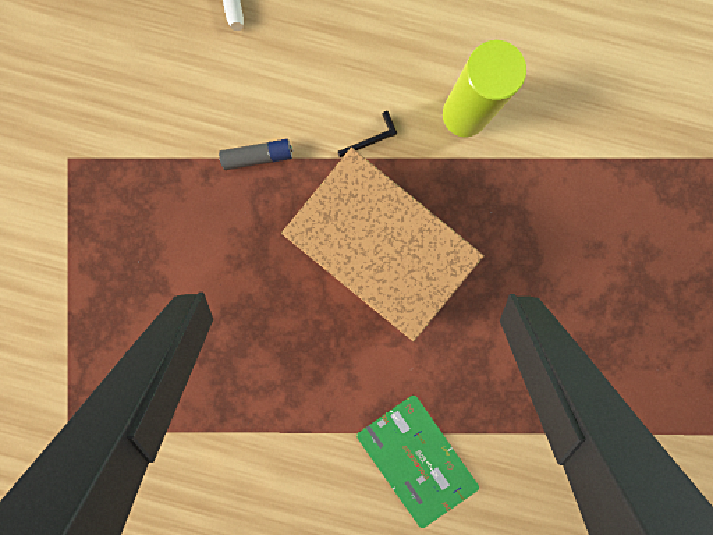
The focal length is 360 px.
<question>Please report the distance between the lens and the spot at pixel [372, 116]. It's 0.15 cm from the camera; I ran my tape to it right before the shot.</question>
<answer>It looks closer to 26.8 cm, so I'd double-check that 0.15 cm.</answer>
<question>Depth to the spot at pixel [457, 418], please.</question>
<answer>26.8 cm</answer>
